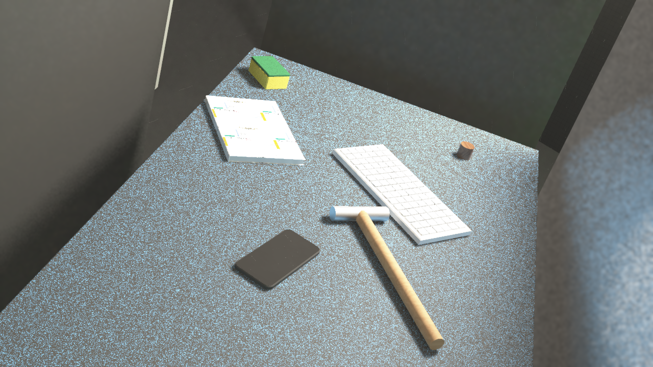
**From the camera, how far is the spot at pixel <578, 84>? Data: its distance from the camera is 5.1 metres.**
5.1 metres

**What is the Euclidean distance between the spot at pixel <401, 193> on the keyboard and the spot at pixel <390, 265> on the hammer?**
0.32 metres

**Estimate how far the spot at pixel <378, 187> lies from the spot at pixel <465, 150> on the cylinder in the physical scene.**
0.4 metres

